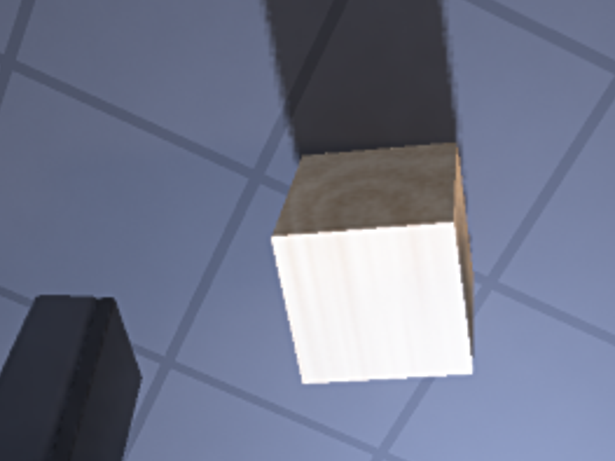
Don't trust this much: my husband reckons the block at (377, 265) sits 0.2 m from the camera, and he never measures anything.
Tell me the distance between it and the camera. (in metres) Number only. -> 0.145
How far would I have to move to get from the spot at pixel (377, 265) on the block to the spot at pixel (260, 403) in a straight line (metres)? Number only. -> 0.065
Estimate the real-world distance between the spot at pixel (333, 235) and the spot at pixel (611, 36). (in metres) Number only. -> 0.056
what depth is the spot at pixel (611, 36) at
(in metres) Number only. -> 0.148
